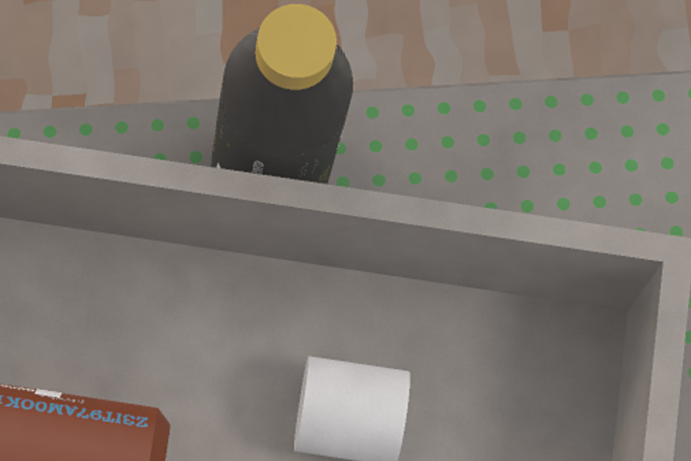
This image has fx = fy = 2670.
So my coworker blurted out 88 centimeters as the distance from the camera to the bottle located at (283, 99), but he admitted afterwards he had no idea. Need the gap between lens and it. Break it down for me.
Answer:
Physical size ≈ 5.0 cm
Endpoints: (223, 81), (351, 99)
Size in the image = sqrt((351 - 223)^2 + (99 - 81)^2) = 129 px
Depth = focal length * physical size / size in the image = 2670 * 5.0 / 129 = 103.5 cm
